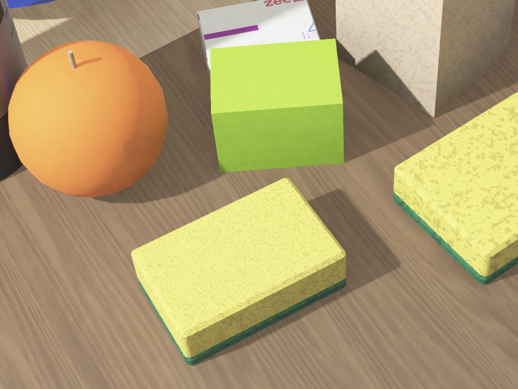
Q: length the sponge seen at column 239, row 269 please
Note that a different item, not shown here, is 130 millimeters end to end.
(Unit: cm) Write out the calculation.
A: Depth ≈ 52.7 cm
Edge pixels: (155, 311), (324, 224)
Apparent span = √((324 − 155)² + (311 − 224)²) = 190 px
Focal length ≈ 1120 px
True span = depth × apparent span ÷ focal length = 52.7 × 190 ÷ 1120 = 8.9 cm
